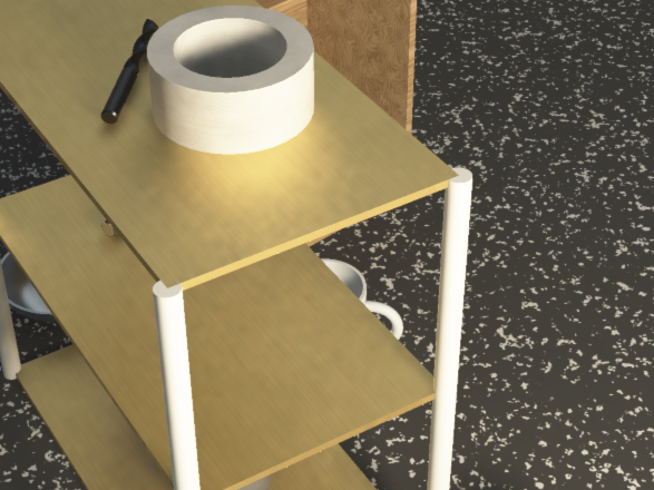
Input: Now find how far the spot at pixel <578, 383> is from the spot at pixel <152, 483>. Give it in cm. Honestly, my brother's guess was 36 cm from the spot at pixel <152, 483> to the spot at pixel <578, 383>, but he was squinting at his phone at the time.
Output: 40.3 cm
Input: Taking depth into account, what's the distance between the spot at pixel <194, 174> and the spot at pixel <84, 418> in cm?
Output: 43.5 cm
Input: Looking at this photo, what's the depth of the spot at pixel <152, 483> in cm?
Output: 122.1 cm
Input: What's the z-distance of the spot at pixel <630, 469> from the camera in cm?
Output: 124.1 cm
